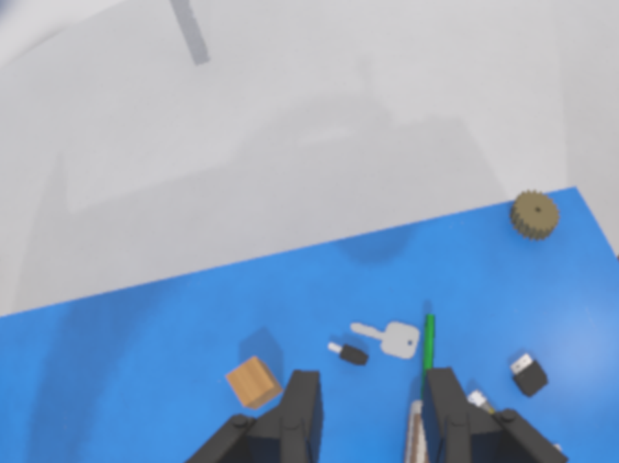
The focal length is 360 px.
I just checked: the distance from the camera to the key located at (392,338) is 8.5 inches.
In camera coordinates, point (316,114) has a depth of 47.5 inches.
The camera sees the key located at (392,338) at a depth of 8.5 inches.
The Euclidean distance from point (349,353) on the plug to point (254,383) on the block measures 2.3 inches.
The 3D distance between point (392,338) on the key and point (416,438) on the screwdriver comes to 2.6 inches.
